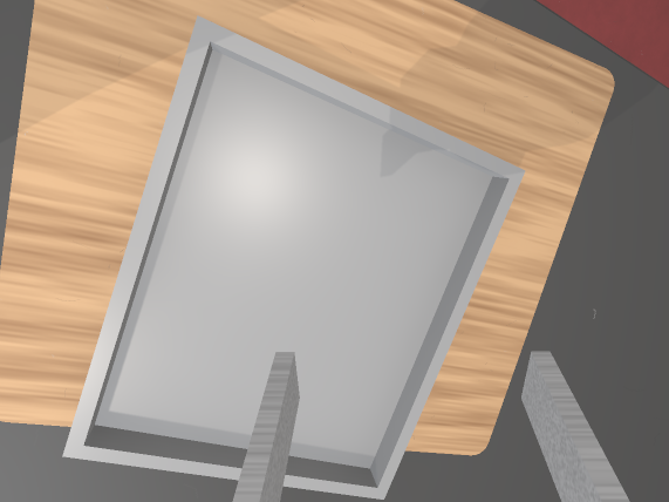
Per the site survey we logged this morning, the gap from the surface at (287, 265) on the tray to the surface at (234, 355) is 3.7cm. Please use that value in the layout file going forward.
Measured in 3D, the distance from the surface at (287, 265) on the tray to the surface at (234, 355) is 3.7cm.
